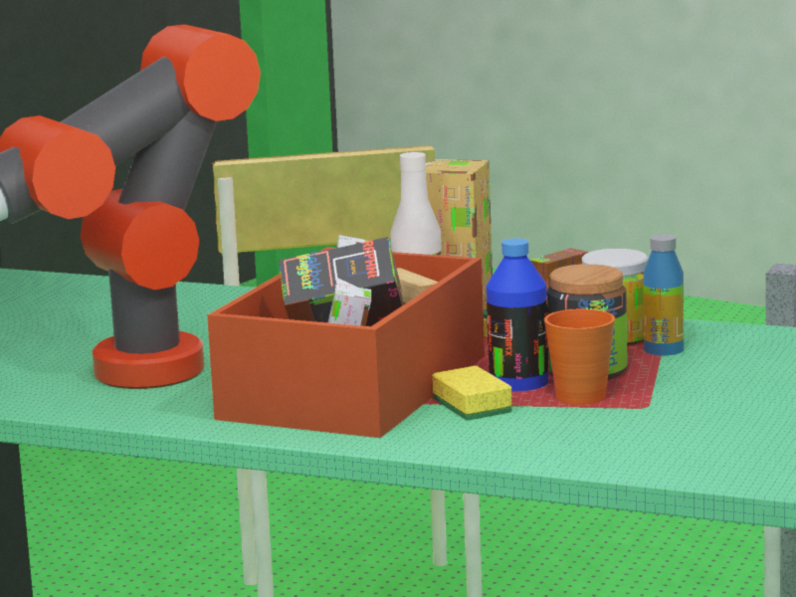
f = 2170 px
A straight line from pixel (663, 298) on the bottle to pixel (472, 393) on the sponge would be 31 cm long.
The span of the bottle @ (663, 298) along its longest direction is 14 cm.
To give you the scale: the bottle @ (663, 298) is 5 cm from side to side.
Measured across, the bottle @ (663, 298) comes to 5 cm.
